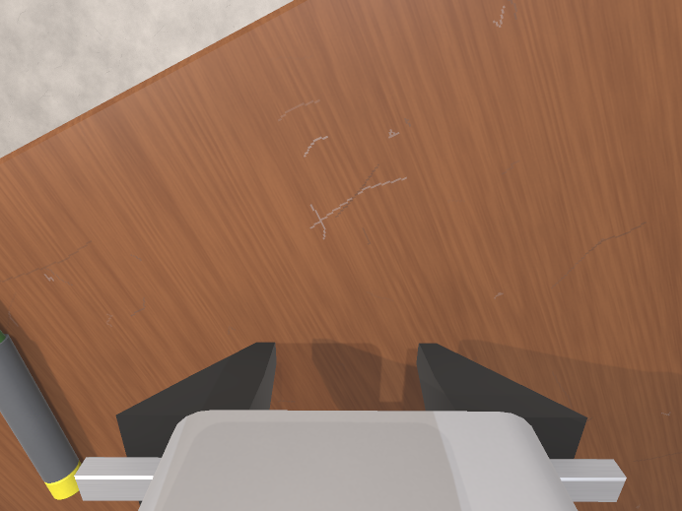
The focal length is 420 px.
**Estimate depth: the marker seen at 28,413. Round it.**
16 centimeters

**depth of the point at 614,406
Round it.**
18 centimeters

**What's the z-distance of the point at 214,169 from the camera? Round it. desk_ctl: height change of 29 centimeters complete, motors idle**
14 centimeters

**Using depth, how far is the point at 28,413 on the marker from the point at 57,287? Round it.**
5 centimeters

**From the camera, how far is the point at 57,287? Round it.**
15 centimeters

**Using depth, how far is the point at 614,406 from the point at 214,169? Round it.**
19 centimeters

